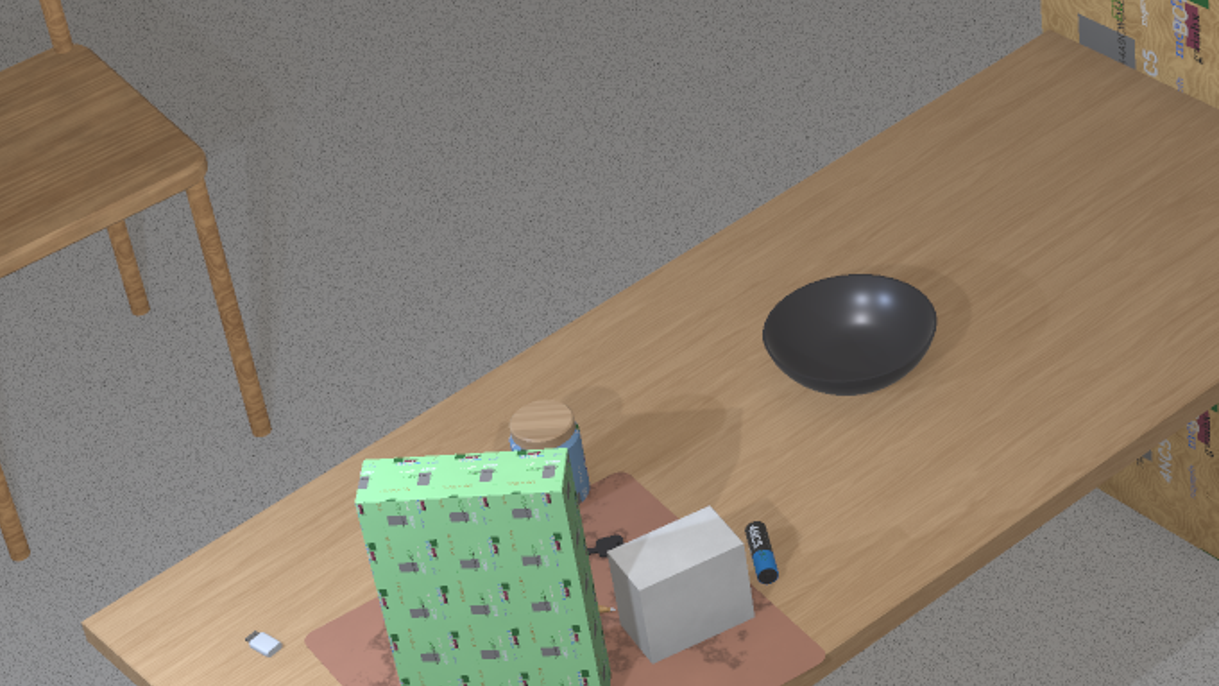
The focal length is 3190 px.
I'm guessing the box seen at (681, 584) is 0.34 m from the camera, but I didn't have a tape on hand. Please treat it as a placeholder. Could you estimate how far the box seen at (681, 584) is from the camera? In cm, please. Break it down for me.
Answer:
True size ≈ 13.0 cm
Opposite edges: (619, 612), (745, 555)
Apparent size = sqrt((745 - 619)^2 + (612 - 555)^2) = 138 px
Distance from the camera = focal length * true size / apparent size = 3190 * 13.0 / 138 = 300.5 cm
